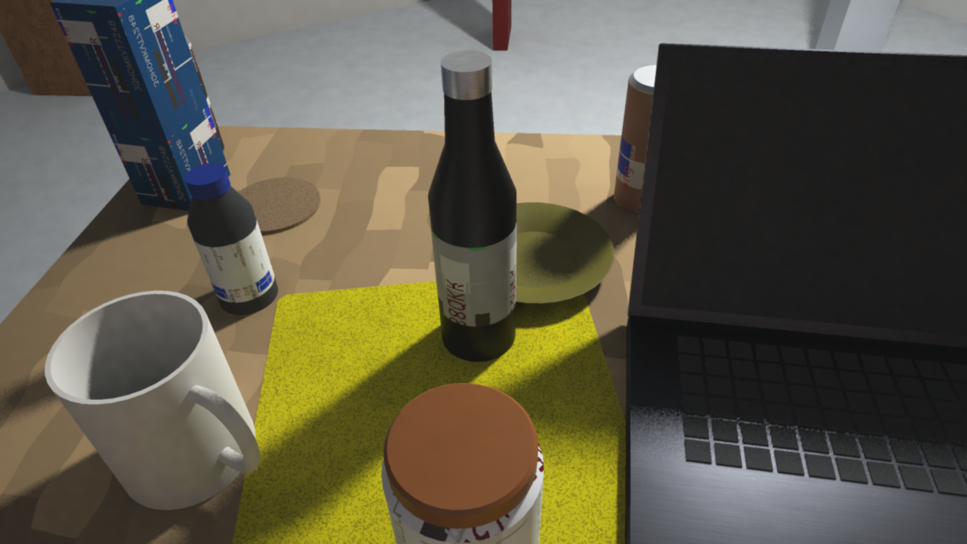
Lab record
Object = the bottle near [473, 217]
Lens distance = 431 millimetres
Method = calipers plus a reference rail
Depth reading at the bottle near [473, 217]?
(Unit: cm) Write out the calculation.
Distance from the camera ~ 43.1 cm (your figure)
There's nothing to calculate: the depth is 43.1 cm.
